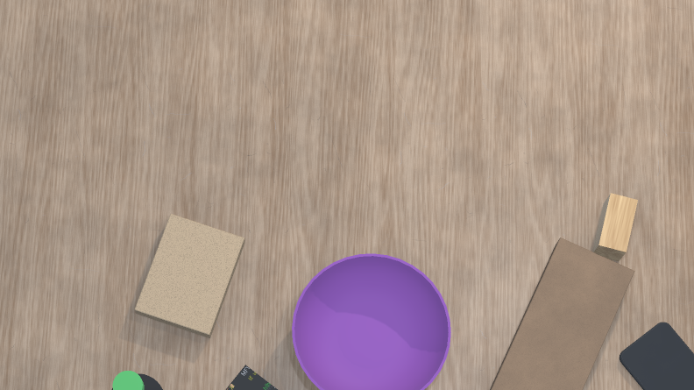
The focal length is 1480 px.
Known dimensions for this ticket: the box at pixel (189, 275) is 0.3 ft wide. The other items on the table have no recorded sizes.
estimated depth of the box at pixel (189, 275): 5.5 ft.
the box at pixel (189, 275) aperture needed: 0.3 ft.
